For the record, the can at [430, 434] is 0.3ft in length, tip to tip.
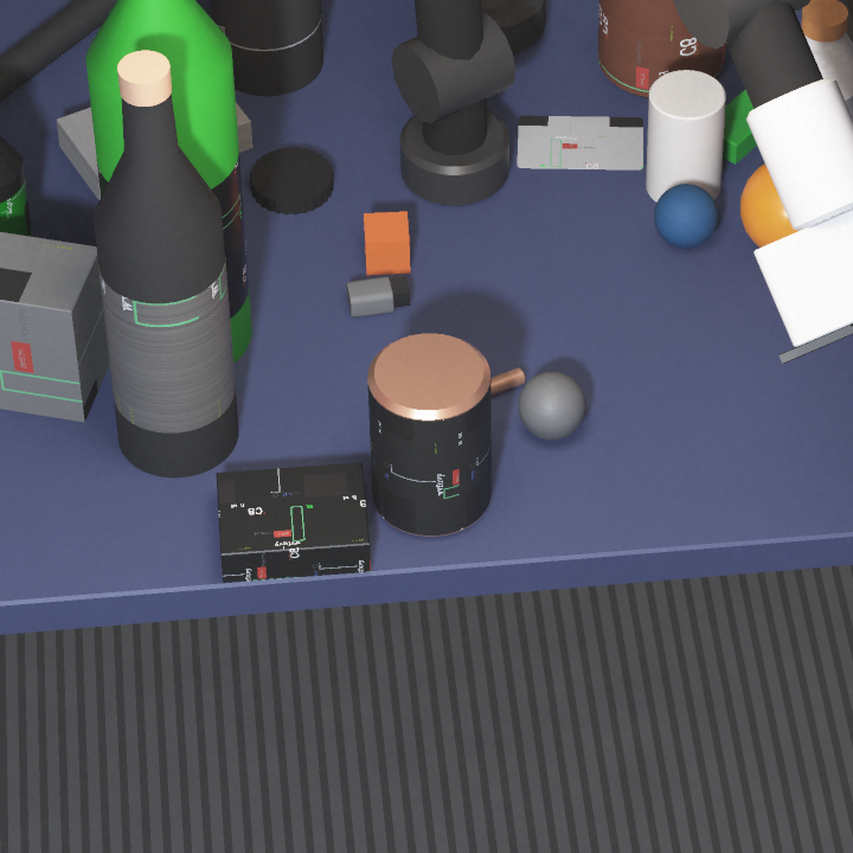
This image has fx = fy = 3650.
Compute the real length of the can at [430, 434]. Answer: The span of the can at [430, 434] along its longest direction is 0.3ft.
